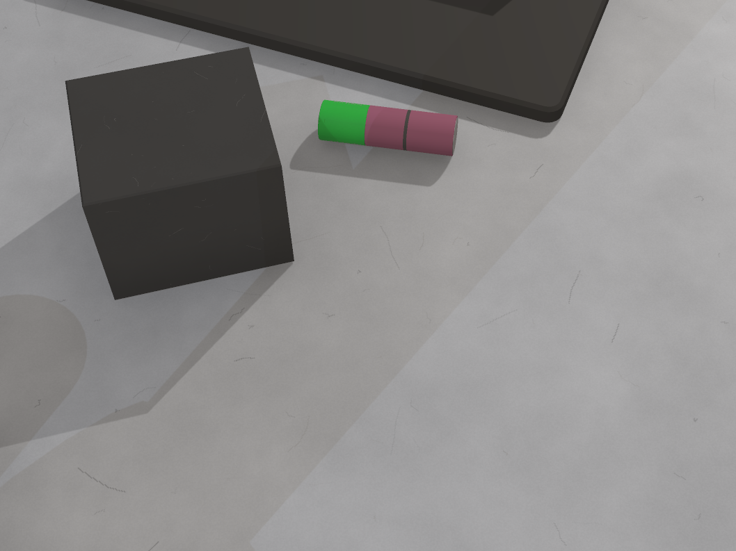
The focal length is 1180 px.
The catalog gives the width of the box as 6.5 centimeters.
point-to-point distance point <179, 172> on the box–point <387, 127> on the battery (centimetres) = 9.7
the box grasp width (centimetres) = 6.5
